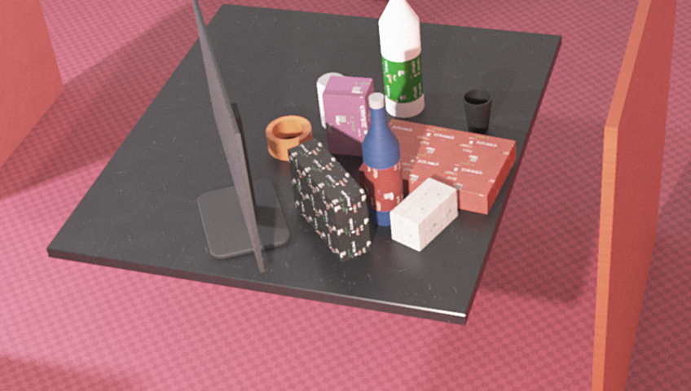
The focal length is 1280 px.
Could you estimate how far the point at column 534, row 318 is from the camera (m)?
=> 3.27 meters
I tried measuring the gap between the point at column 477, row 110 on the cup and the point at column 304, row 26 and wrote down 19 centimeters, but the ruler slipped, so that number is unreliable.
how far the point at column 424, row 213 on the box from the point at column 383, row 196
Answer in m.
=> 0.1 meters
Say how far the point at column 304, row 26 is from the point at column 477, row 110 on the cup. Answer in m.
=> 0.67 meters
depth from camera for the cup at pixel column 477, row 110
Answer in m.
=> 2.82 meters
